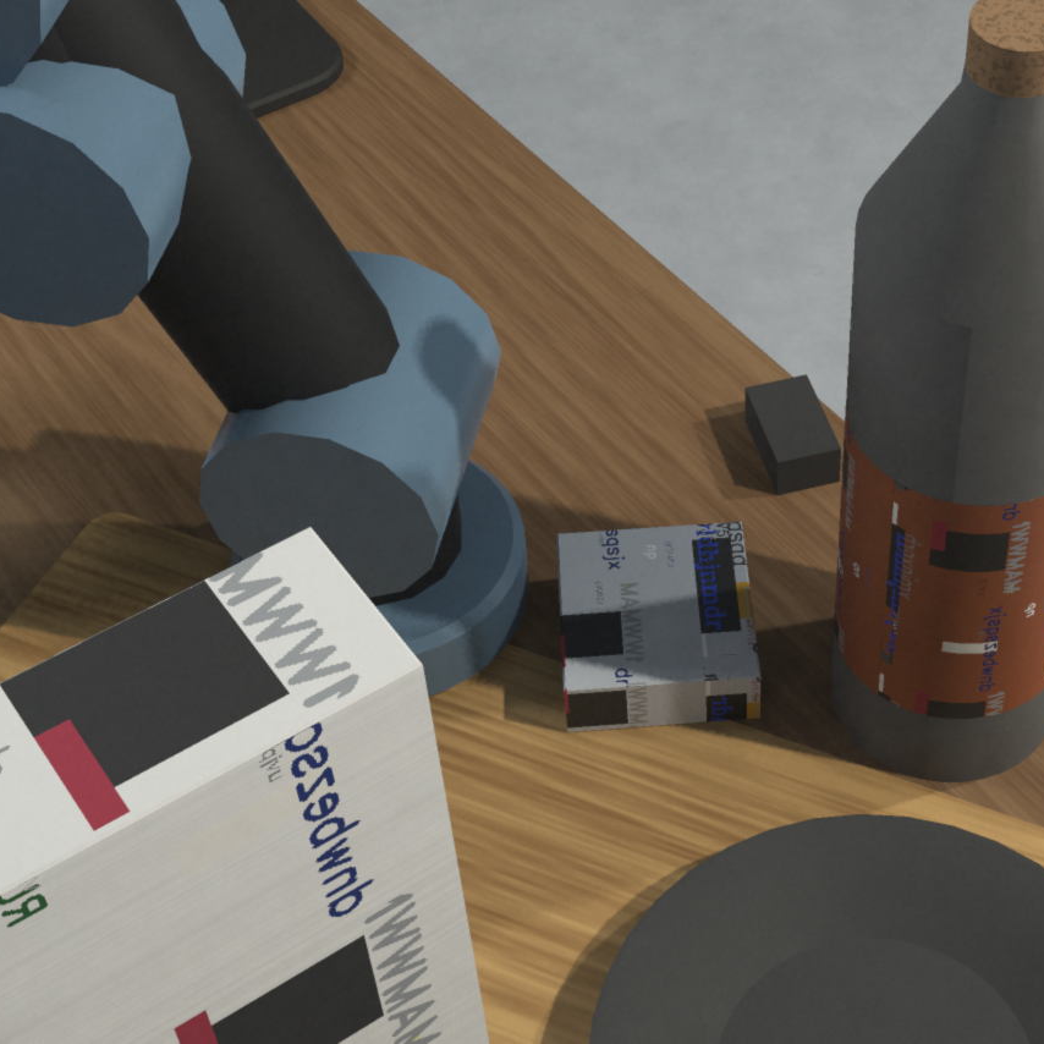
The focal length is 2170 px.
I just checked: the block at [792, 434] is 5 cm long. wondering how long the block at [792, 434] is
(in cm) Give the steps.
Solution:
Real size = 5.0 cm (as stated)
There's nothing to calculate: the length is 5.0 cm.
